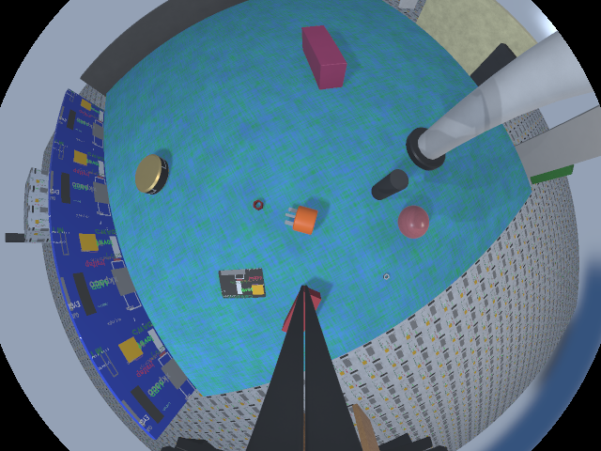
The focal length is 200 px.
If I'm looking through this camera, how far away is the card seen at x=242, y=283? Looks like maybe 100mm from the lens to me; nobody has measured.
341mm.
